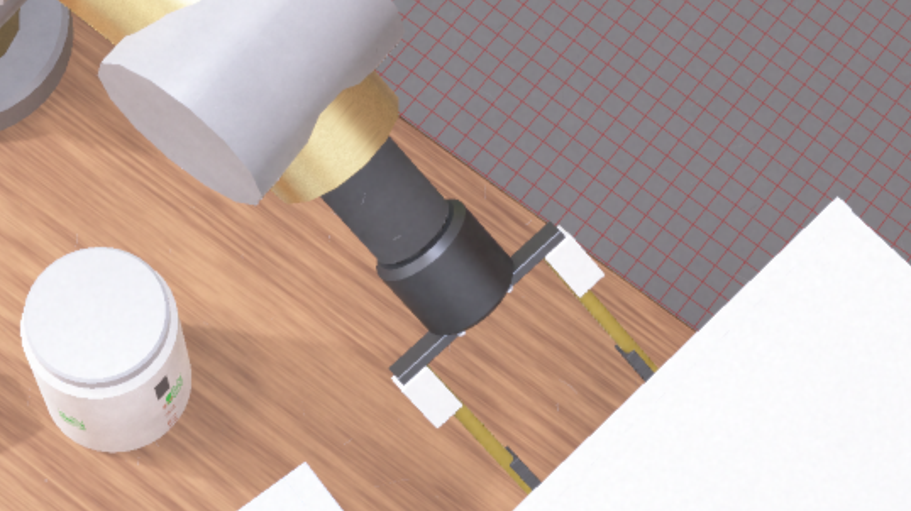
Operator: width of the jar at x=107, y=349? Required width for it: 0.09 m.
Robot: In reality, the jar at x=107, y=349 is 0.08 m wide.
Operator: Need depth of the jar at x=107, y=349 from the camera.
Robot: In camera coordinates, the jar at x=107, y=349 has a depth of 1.6 m.
